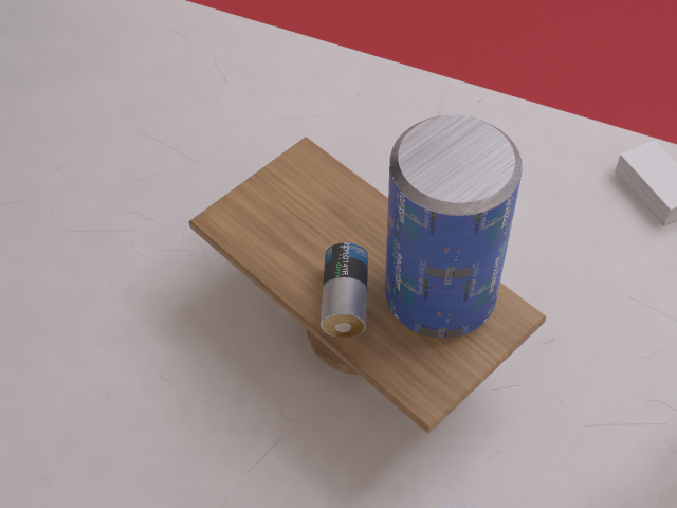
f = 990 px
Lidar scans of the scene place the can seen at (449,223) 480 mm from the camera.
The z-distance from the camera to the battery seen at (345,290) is 559 mm.
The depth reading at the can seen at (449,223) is 480 mm.
